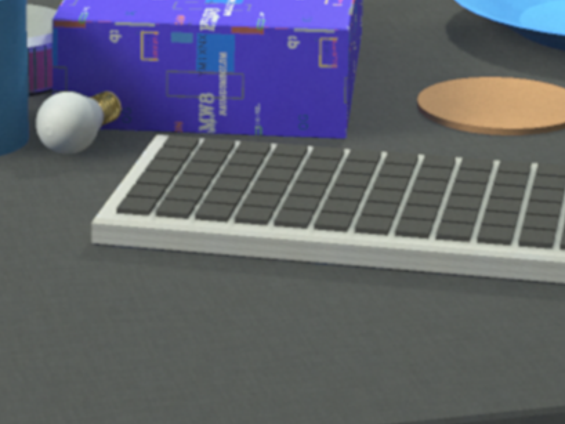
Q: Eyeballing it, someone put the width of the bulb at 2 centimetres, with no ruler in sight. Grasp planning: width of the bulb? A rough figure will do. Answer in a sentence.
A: My estimate is 3 centimetres.
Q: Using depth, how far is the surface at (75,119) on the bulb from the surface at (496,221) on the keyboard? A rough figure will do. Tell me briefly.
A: Somewhere around 24 centimetres.
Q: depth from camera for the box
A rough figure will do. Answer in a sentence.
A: The box sits about 127 centimetres away.
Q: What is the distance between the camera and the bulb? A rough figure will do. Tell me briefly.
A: Looks like 124 centimetres.
